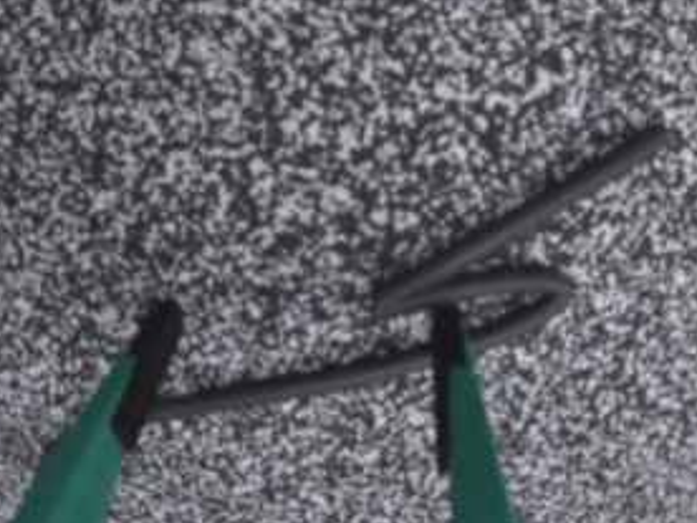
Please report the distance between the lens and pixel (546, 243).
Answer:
120mm.
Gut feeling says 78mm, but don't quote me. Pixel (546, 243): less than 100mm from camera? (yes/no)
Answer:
No.
